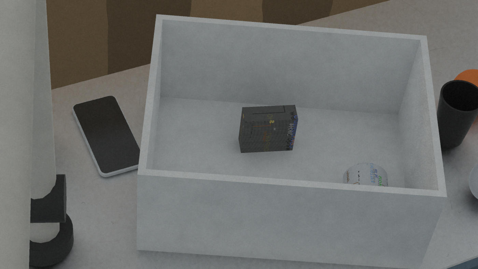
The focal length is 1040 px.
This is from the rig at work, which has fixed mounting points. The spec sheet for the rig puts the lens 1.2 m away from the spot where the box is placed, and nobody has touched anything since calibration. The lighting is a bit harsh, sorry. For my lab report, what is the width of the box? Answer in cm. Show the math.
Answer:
Distance: about 120.0 cm (given)
Edges: (239, 130), (296, 127)
Span in pixels = sqrt((296 - 239)^2 + (130 - 127)^2) = 57 px
Actual span = distance * span in pixels / focal length = 120.0 * 57 / 1040 = 6.6 cm
